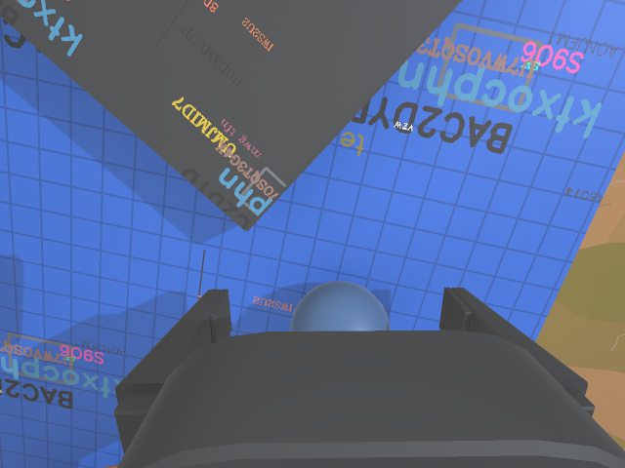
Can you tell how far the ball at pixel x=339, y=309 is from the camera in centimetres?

11.9 cm

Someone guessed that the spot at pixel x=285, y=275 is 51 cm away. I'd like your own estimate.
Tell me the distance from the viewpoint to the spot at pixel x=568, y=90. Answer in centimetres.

12.4 cm

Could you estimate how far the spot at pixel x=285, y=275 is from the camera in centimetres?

15 cm

